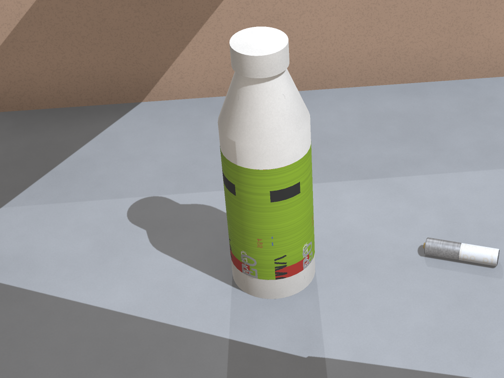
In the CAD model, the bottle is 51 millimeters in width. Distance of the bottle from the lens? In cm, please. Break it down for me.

Physical size = 5.1 cm (from the question)
Edge pixels: (222, 164), (311, 160)
Apparent size = √((311 - 222)² + (164 - 160)²) = 89 px
Focal length ≈ 1050 px
Distance from the camera = focal length × physical size / apparent size = 1050 × 5.1 / 89 = 60.2 cm
